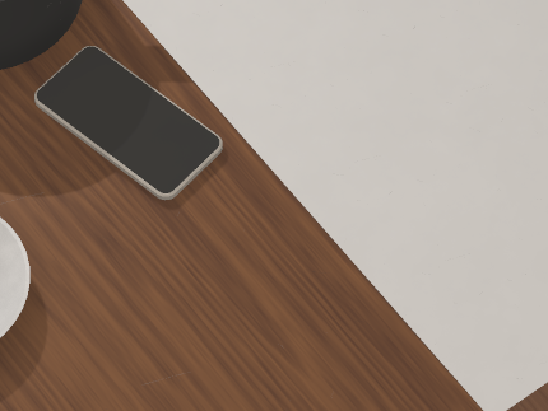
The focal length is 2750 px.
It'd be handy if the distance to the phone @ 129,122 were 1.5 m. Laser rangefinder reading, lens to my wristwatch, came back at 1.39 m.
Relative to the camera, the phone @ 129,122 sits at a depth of 2.16 m.
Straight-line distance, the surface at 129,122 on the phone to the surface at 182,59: 1.08 m.
